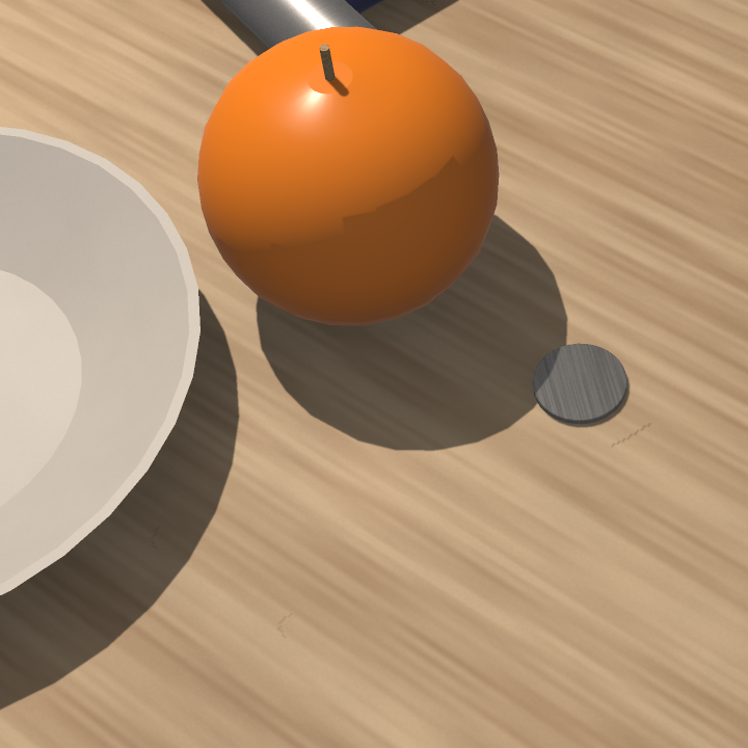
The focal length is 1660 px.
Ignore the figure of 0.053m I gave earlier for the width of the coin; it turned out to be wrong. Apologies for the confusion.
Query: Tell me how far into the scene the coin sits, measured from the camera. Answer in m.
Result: ~0.443 m
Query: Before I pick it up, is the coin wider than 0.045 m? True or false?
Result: false
